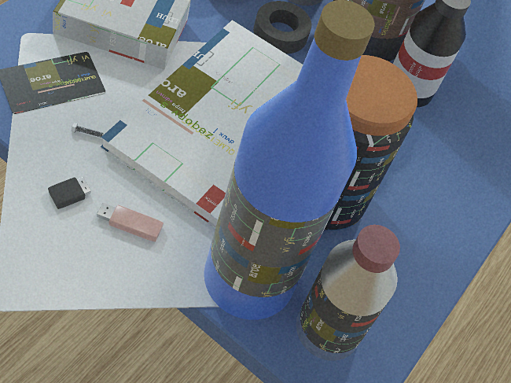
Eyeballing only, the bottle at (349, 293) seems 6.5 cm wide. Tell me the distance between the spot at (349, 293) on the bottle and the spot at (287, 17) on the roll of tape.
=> around 37.2 cm
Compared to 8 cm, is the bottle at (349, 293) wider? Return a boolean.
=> false
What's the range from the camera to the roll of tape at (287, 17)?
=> around 86.3 cm
